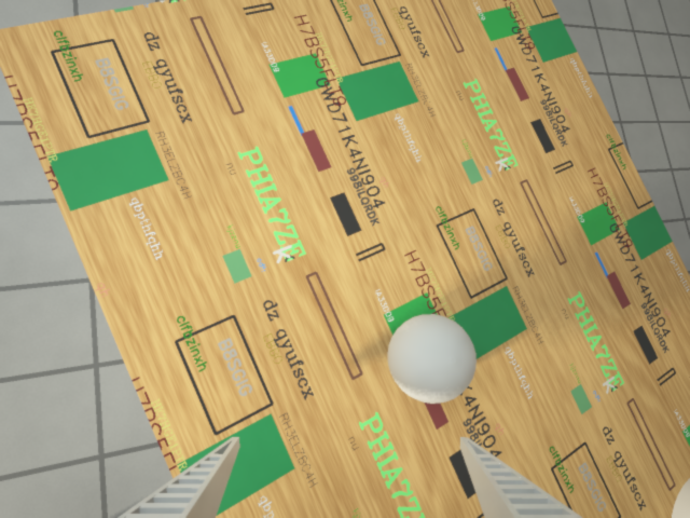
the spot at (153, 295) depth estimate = 0.203 meters
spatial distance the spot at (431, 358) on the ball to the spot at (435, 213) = 0.103 meters
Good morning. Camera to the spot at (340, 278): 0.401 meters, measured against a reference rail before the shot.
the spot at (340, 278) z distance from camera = 0.401 meters
